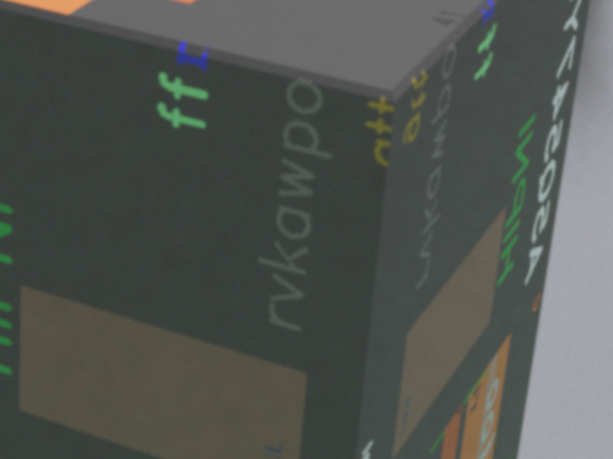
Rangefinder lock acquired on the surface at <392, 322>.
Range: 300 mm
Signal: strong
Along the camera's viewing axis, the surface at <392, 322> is 300 mm out.
